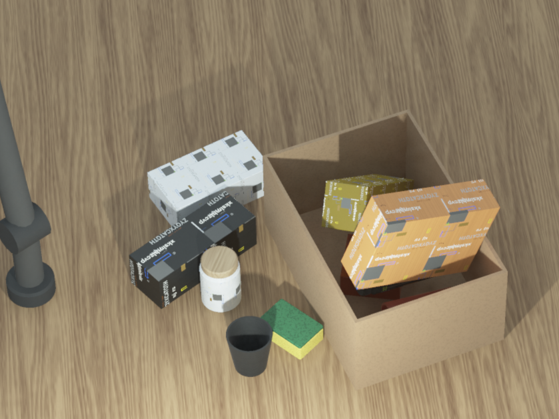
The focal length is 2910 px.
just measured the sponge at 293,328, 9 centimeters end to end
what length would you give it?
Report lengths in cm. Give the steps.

True size = 9.0 cm (from the question)
Answer: 9.0 cm
